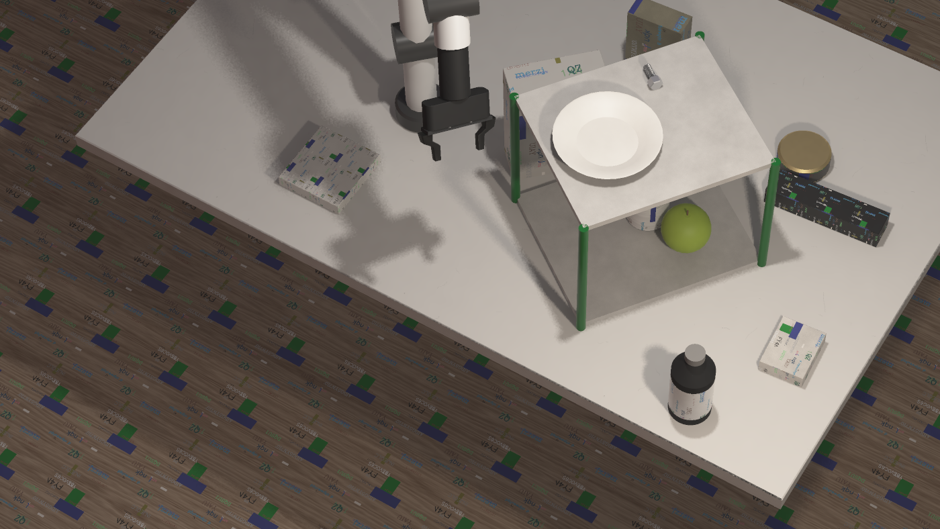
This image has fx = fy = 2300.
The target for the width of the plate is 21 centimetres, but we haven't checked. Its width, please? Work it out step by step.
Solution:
Depth ≈ 334.2 cm
Opposite edges: (552, 135), (662, 135)
Size in the image = 662 - 552 = 110 px
Actual size = depth · size in the image / focal length = 334.2 · 110 / 2300 = 16.0 cm
